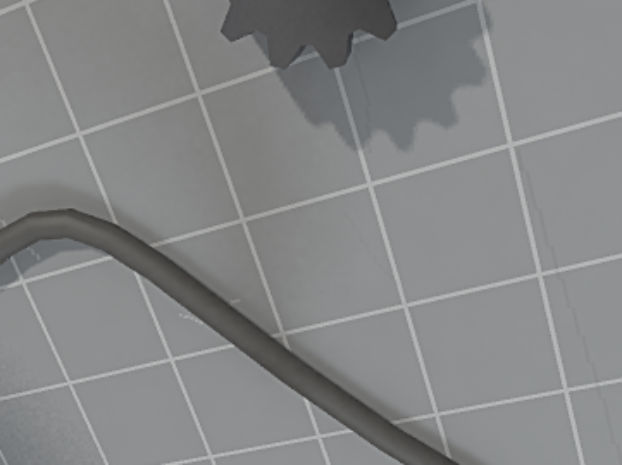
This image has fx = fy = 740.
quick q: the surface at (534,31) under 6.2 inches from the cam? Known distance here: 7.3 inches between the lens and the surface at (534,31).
Nope.
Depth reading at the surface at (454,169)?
7.8 inches.
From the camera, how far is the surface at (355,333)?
8.5 inches.
